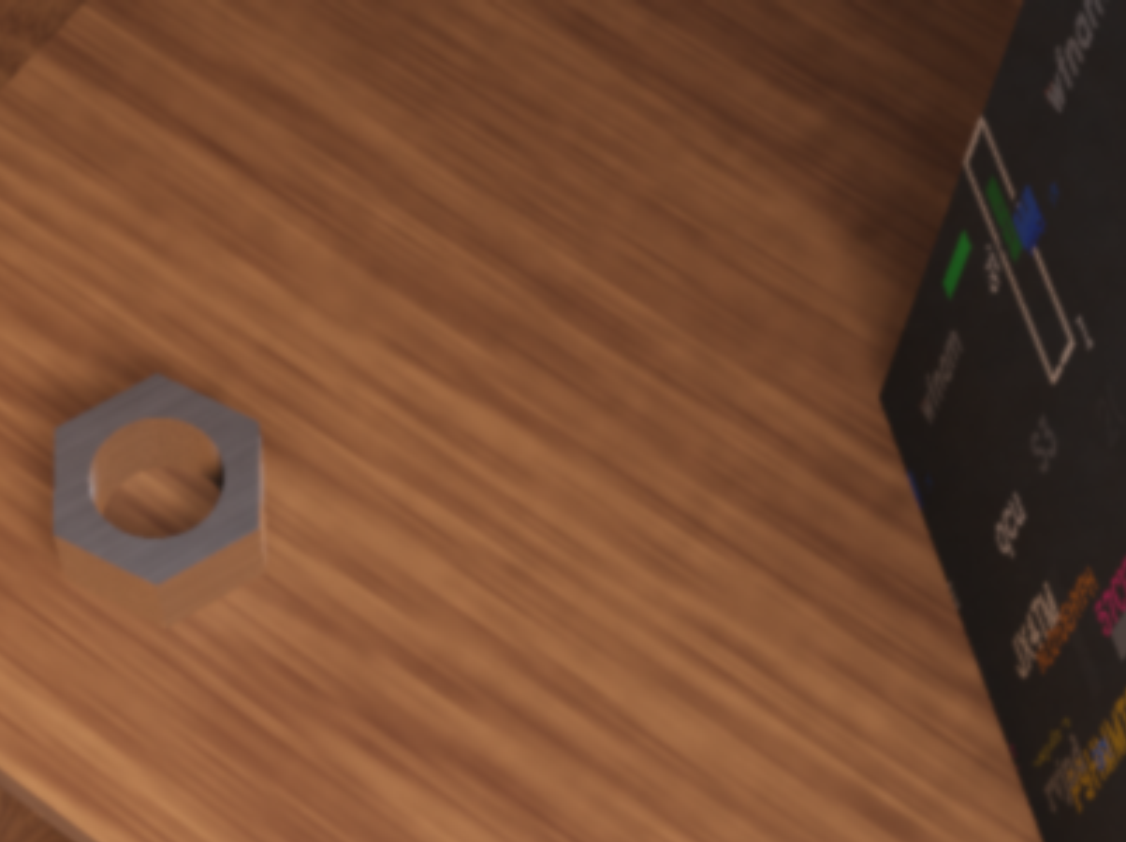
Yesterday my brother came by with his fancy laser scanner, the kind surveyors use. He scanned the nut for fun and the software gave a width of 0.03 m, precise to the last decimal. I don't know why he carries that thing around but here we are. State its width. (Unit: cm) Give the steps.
Real span ≈ 3.0 cm (from the question)
There's nothing to calculate: the width is 3.0 cm.
